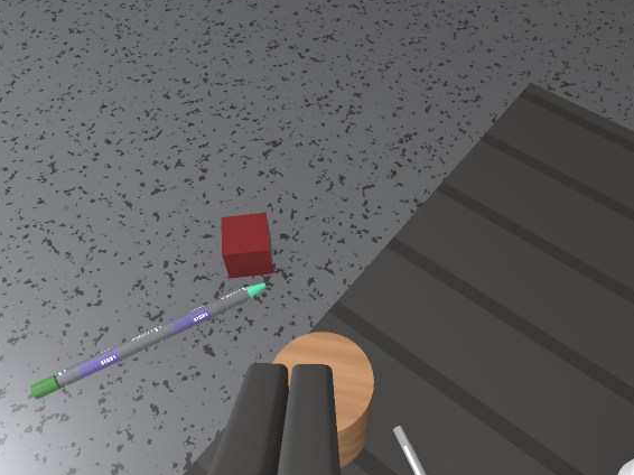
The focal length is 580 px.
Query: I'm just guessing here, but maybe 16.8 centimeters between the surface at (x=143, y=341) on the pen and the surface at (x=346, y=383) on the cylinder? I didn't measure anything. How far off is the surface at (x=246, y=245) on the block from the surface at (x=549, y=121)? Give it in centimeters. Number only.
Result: 23.6
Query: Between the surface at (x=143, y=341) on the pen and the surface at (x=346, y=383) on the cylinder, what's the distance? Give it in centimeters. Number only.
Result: 13
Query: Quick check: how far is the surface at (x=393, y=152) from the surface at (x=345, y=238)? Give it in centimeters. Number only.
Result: 7.7
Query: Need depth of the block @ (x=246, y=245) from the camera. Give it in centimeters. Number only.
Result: 32.7
